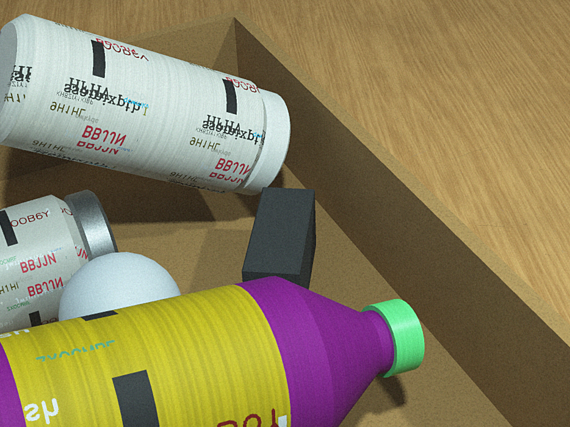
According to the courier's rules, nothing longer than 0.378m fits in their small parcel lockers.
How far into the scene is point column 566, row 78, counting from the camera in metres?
About 0.684m from the camera.

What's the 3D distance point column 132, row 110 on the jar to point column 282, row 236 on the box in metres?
That's roughly 0.097m.

